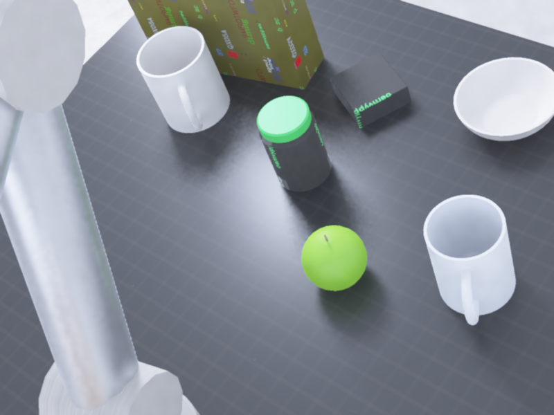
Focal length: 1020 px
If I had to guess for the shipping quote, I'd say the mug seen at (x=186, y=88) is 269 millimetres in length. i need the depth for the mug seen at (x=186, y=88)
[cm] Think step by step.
True size ≈ 13.8 cm
Endpoints: (160, 32), (208, 127)
Apparent size = sqrt((208 - 160)^2 + (127 - 32)^2) = 106 px
Depth = focal length * true size / apparent size = 1020 * 13.8 / 106 = 132.8 cm
